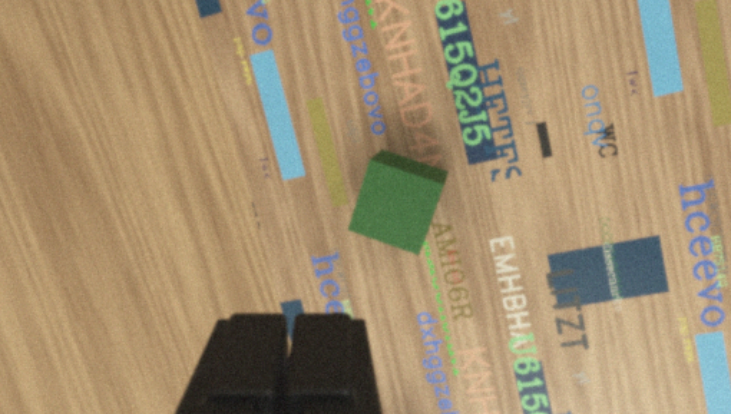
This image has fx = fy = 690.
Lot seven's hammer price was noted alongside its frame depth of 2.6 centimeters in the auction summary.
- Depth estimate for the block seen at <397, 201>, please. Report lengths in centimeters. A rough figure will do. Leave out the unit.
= 26
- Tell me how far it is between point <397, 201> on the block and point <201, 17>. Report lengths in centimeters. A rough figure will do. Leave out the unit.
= 12
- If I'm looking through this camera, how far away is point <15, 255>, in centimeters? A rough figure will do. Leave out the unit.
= 34
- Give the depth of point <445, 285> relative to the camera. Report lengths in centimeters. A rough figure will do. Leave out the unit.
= 30
